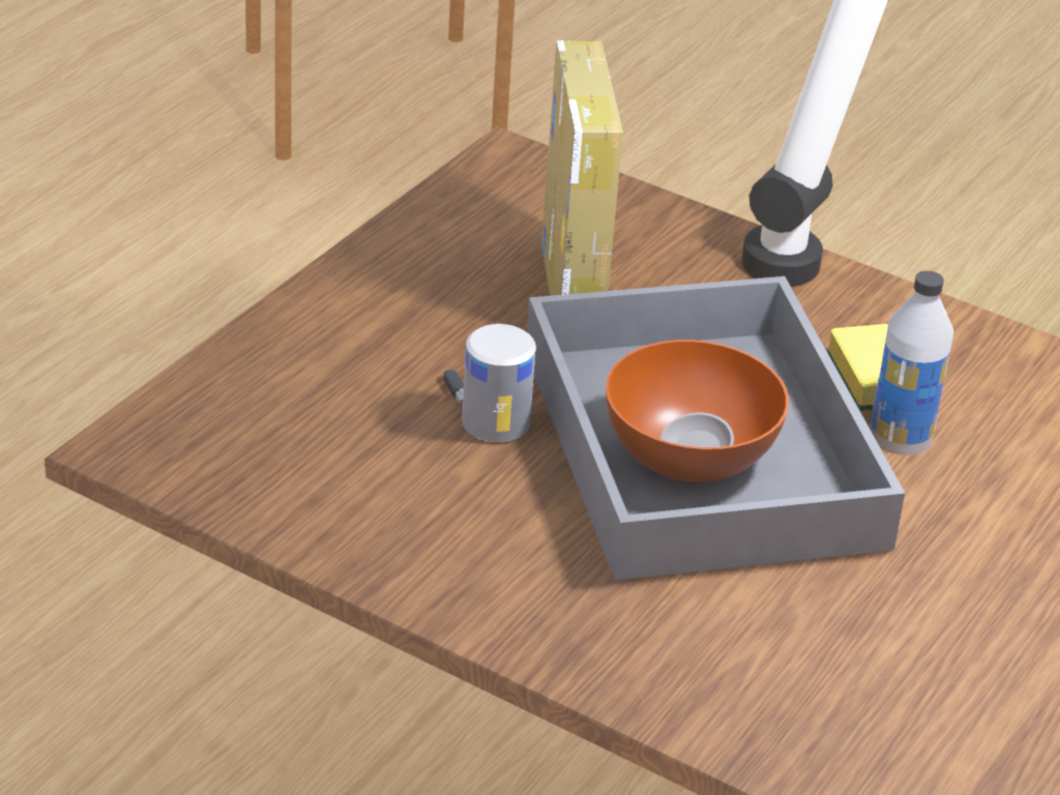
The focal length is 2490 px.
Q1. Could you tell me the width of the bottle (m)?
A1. 0.07

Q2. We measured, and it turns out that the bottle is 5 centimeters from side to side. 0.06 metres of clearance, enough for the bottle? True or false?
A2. True.

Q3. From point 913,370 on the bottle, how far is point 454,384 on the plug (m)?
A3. 0.37

